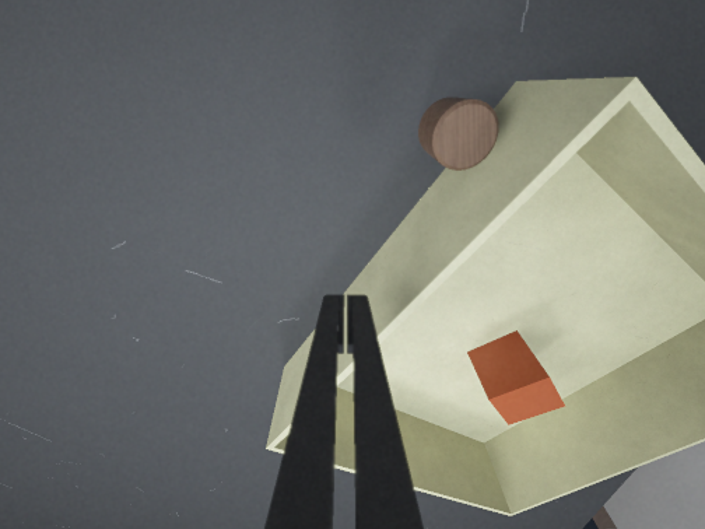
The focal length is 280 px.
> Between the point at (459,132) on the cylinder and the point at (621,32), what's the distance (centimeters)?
~8.3 cm
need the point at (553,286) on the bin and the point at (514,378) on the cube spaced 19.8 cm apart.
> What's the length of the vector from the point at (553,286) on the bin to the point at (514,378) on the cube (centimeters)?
~6.6 cm
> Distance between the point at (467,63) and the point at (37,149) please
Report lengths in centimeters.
~20.6 cm
